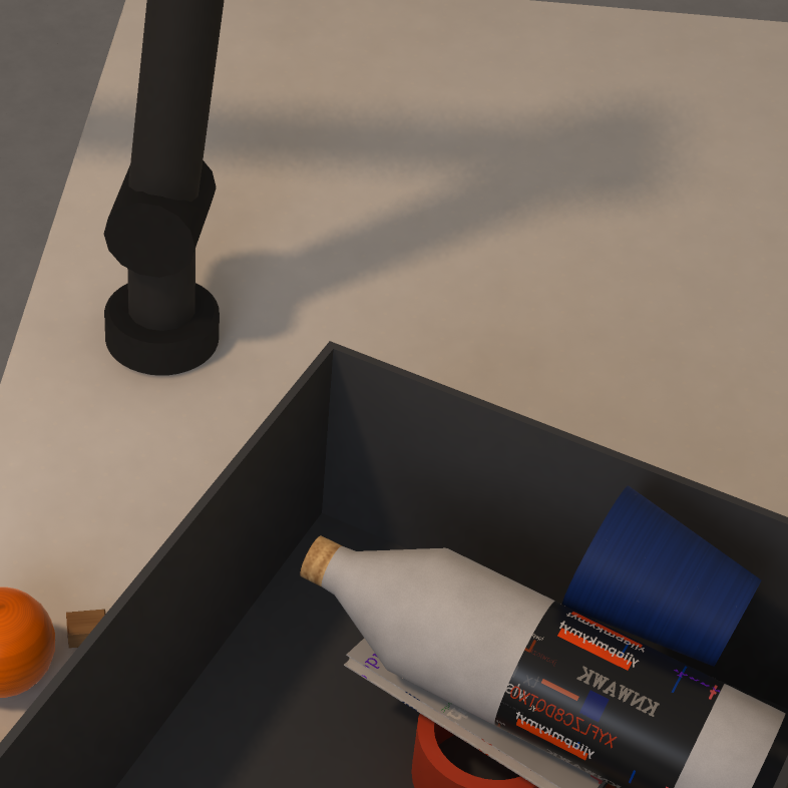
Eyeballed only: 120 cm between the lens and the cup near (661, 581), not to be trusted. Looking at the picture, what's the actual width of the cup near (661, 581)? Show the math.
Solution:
Distance from the camera ≈ 120.8 cm
Endpoints: (592, 543), (737, 623)
Span in the image = √((737 - 592)² + (623 - 543)²) = 166 px
Focal length ≈ 1950 px
Real span = distance from the camera × span in the image / focal length = 120.8 × 166 / 1950 = 10.3 cm
